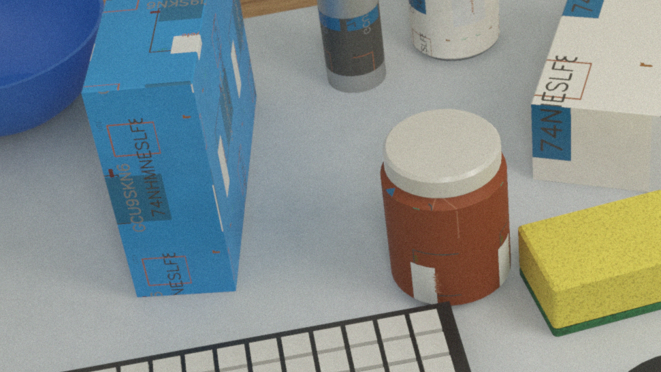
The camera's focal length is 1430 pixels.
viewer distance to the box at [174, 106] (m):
0.8
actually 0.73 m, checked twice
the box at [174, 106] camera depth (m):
0.73
